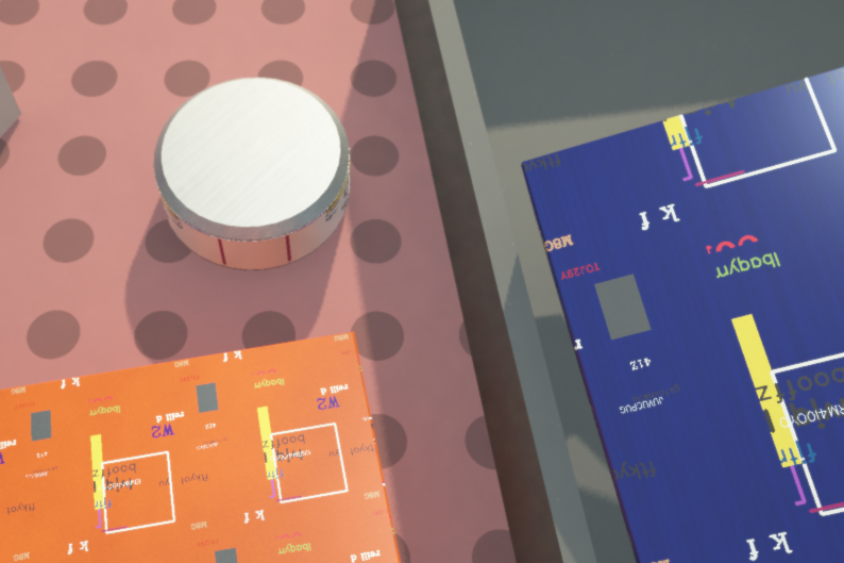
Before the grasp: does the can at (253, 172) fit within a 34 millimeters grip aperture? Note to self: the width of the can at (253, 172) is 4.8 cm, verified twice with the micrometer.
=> No
